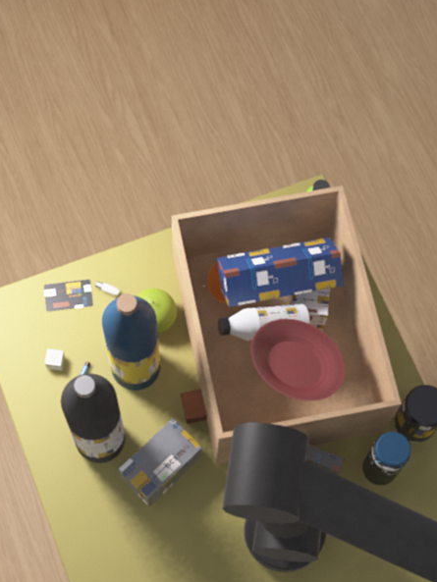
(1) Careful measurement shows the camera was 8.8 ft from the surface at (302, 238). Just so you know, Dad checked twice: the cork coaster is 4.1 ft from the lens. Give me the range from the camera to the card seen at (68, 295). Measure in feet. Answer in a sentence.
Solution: Seen from the camera, the card seen at (68, 295) lies at a depth of 8.6 ft.
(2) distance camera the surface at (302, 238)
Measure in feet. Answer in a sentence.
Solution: The camera sees the surface at (302, 238) at a depth of 8.8 ft.
